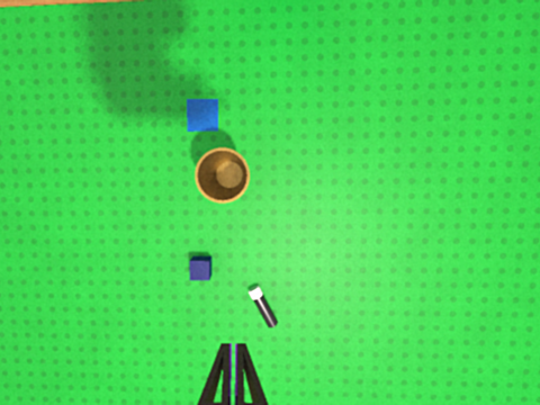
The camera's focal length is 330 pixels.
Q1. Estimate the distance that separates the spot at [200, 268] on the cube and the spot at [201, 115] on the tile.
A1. 23 centimeters

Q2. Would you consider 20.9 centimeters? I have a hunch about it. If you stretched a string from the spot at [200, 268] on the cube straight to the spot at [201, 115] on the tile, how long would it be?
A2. 23 centimeters

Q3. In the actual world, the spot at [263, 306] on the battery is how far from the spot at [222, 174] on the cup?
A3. 21.1 centimeters

